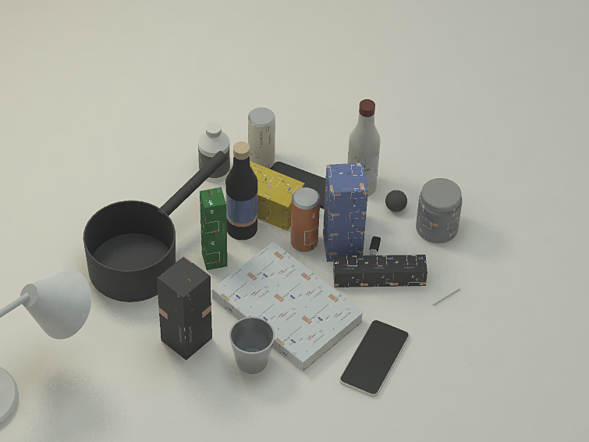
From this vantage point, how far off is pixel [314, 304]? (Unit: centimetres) 316 centimetres.
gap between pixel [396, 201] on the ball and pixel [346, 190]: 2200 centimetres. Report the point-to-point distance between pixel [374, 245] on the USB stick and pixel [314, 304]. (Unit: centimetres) 20 centimetres.
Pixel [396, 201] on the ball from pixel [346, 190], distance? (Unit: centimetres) 2200 centimetres can't be right. It looks like about 23 centimetres.
